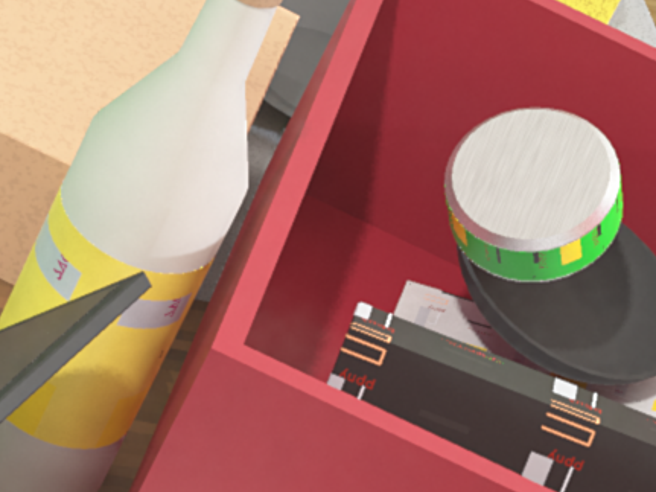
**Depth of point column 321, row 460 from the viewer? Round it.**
1.7 m

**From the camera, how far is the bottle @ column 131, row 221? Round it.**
1.7 m

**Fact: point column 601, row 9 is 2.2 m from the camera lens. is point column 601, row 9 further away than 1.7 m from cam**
yes

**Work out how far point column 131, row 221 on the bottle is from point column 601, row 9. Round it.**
0.6 m

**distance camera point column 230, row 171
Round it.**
1.6 m

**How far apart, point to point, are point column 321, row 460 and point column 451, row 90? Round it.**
0.4 m

